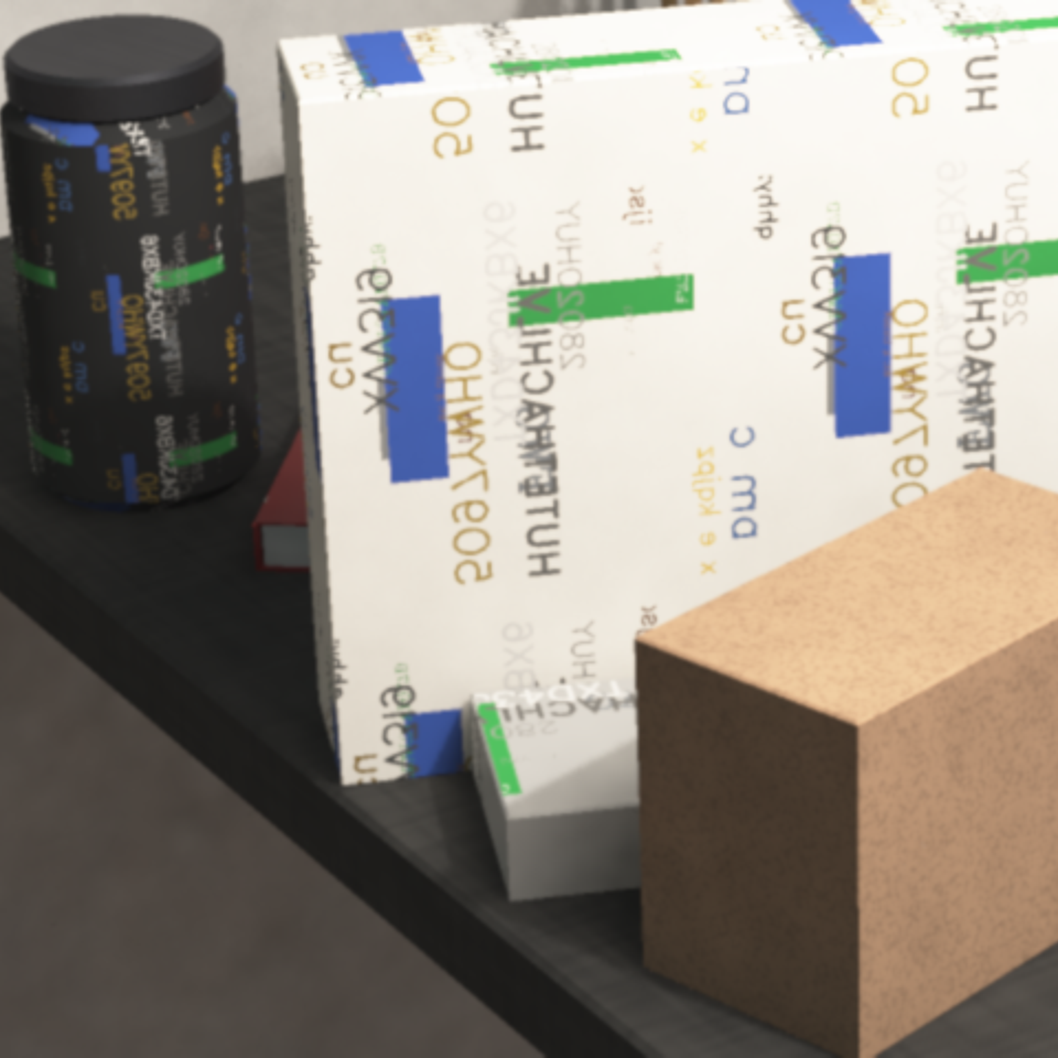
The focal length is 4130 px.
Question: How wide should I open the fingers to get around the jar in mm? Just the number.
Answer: 74

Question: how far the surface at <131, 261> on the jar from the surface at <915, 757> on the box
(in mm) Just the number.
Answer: 391

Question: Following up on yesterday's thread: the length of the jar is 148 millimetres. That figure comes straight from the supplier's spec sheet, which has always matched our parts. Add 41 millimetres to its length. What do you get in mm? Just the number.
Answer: 189

